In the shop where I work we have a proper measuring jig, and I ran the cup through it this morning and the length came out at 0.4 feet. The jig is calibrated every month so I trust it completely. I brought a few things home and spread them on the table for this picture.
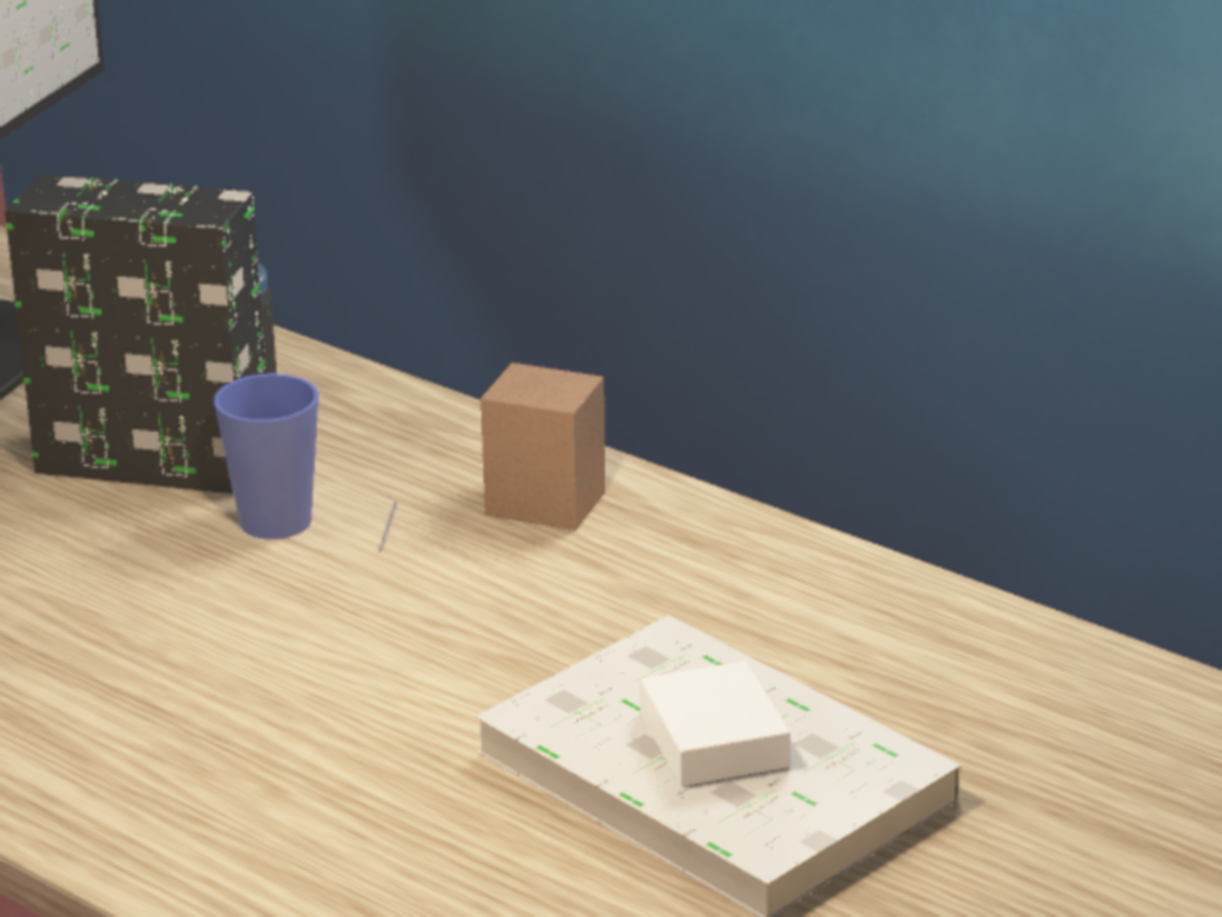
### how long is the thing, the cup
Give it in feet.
0.4

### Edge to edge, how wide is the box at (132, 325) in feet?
0.6

